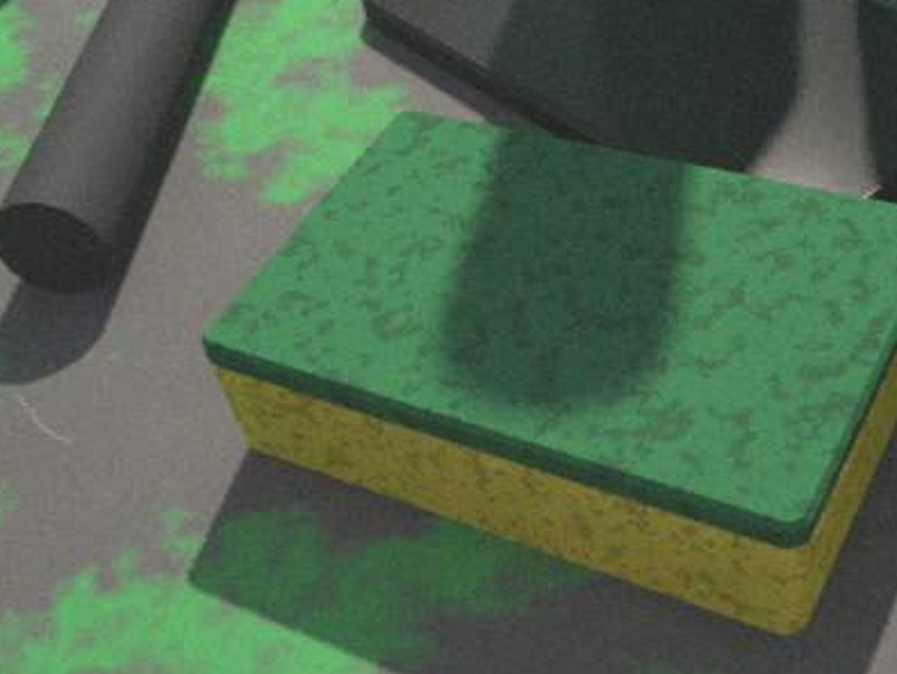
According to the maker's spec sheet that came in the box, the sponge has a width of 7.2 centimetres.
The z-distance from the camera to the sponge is 19.2 centimetres.
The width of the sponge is 7.2 centimetres.
